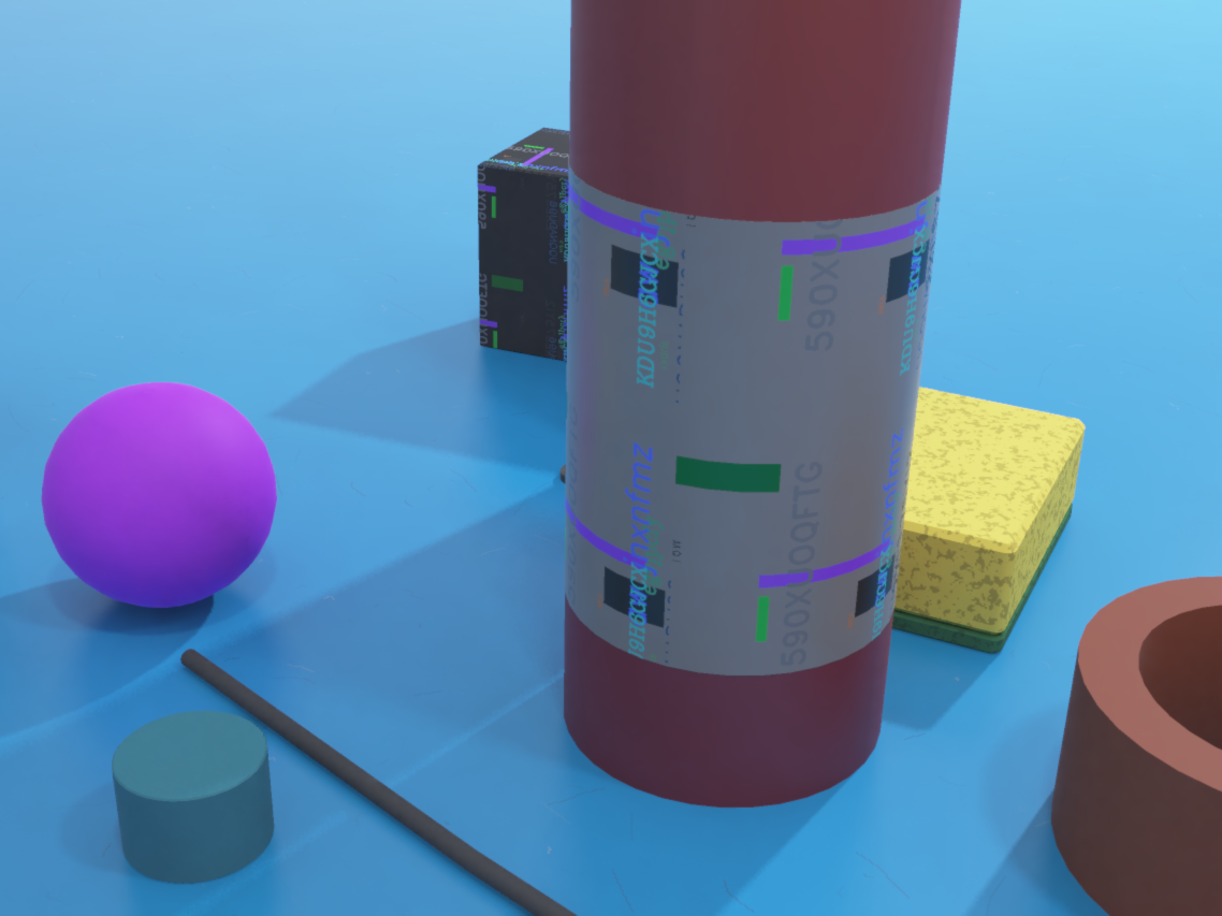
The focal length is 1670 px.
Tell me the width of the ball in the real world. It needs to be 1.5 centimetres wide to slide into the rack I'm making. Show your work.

Depth ≈ 48.0 cm
Edge pixels: (42, 495), (276, 495)
Span in pixels = 276 - 42 = 234 px
True span = depth * span in pixels / focal length = 48.0 * 234 / 1670 = 6.7 cm
